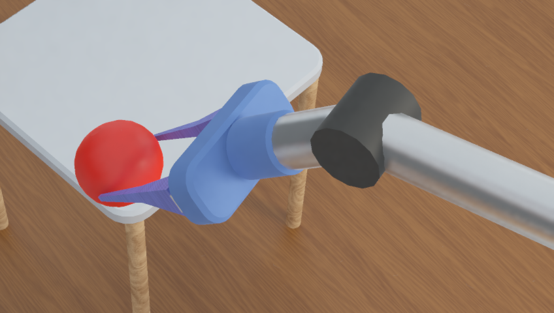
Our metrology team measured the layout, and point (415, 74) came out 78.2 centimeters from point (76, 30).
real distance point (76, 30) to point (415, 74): 78.2 centimeters
